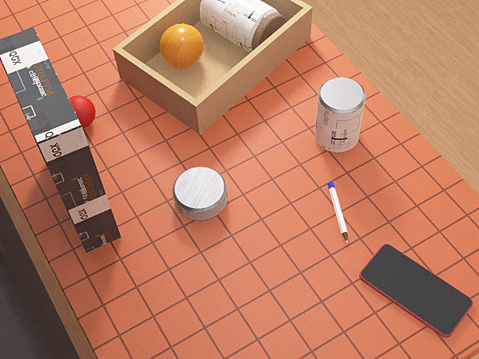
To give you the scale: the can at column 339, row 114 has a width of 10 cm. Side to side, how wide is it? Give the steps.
Physical size ≈ 10.0 cm (from the question)
So the width is 10.0 cm.
